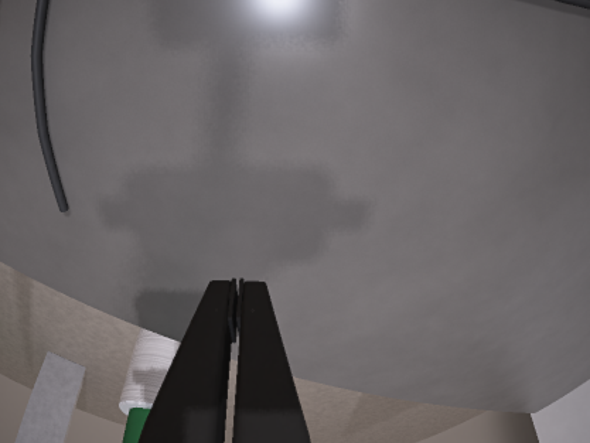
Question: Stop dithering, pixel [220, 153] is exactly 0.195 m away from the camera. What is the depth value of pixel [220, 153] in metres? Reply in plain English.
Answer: That's given as 0.195 m.

